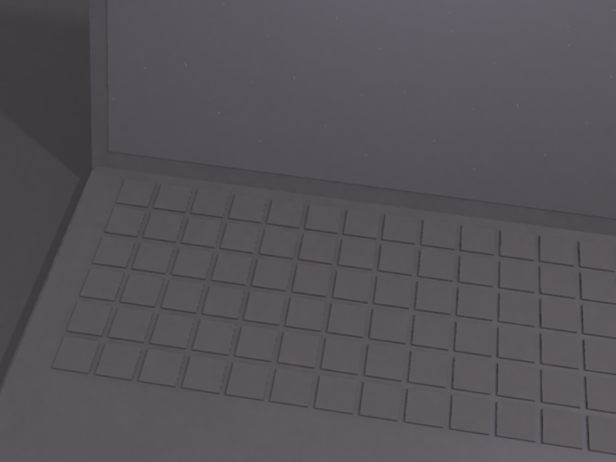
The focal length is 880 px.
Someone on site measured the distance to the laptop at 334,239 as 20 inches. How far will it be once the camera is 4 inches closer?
16 inches
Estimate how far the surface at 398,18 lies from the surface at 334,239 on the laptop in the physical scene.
5 inches
